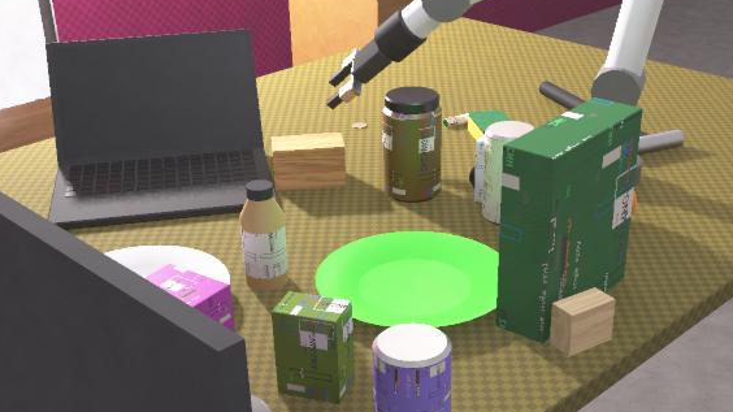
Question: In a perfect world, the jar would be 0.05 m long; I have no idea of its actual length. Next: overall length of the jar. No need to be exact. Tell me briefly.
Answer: 0.15 m.

